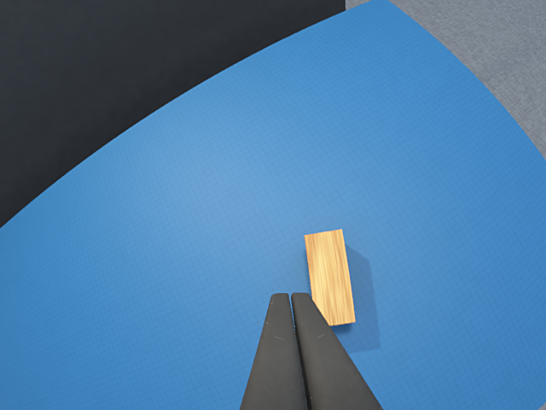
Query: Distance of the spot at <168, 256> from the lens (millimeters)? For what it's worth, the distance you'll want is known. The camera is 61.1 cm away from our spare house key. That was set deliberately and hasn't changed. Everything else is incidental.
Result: 421
